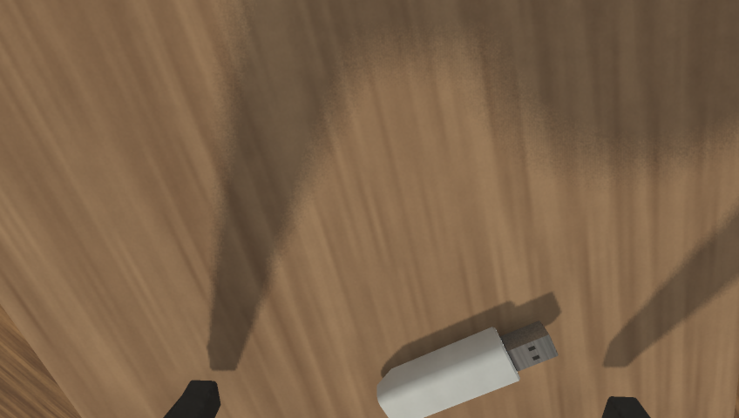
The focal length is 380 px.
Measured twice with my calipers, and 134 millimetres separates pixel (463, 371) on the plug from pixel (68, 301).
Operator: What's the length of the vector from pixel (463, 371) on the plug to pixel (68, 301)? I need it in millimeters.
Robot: 134
